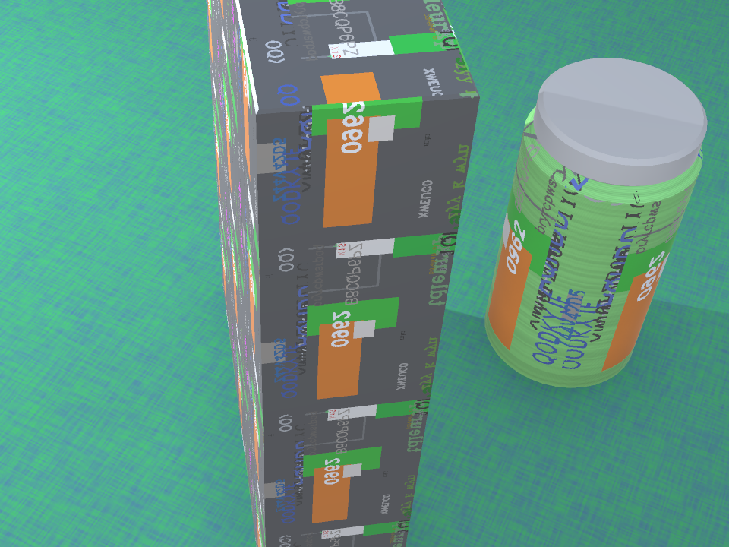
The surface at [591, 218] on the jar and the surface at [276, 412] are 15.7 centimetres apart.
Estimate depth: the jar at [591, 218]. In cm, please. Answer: 39.9 centimetres
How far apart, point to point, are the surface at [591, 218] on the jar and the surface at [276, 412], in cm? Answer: 15.7 centimetres
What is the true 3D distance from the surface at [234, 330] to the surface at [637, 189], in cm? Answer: 15.8 centimetres
